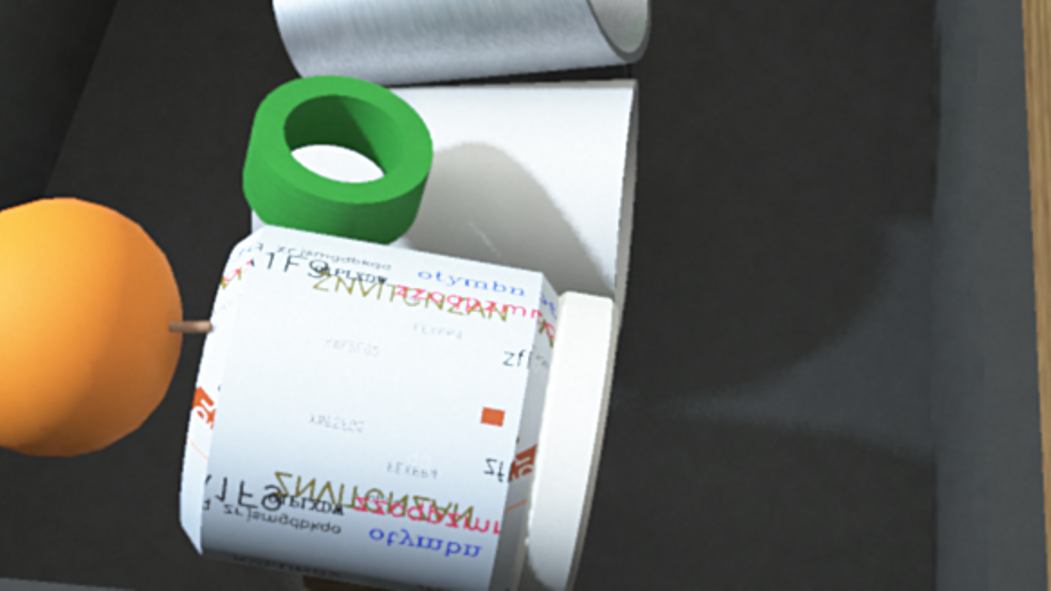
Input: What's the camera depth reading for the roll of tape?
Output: About 658 millimeters.
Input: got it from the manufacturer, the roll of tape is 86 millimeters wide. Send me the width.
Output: 86 millimeters.
